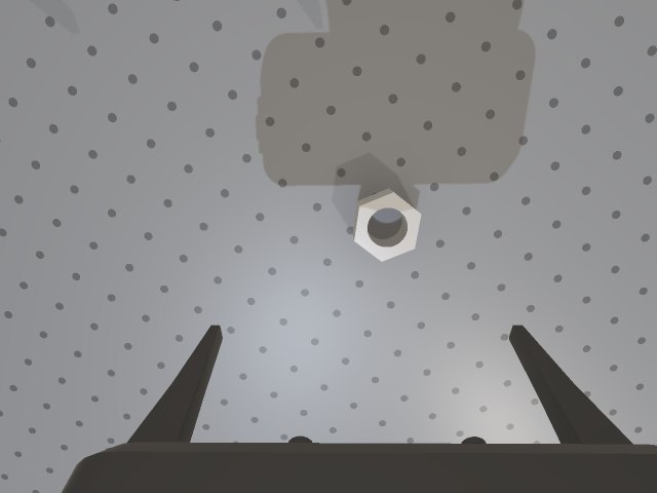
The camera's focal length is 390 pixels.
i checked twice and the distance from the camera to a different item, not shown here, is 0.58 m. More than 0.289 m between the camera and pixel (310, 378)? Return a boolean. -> False
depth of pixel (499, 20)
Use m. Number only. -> 0.193
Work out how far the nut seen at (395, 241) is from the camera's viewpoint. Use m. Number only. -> 0.211
